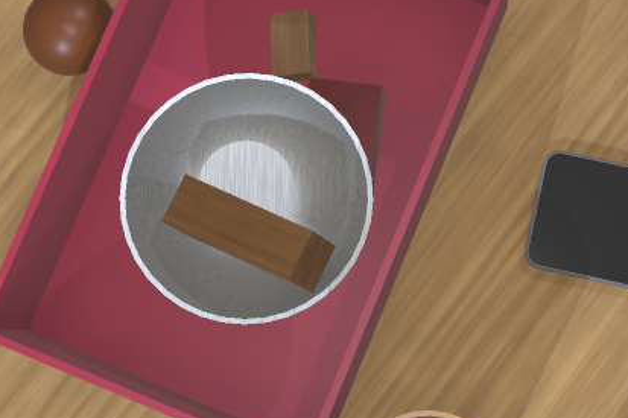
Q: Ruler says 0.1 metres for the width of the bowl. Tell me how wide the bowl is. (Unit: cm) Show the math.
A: Physical size = 10.0 cm (as stated)
No estimate is needed, so the answer is 10.0 cm.
